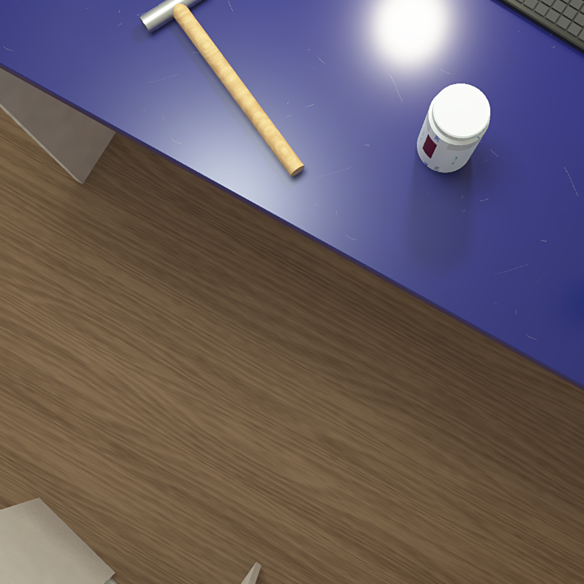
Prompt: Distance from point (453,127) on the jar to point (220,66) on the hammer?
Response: Straight line: 36.2 cm.

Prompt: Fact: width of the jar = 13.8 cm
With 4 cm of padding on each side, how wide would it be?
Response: It works out to 21.8 cm.

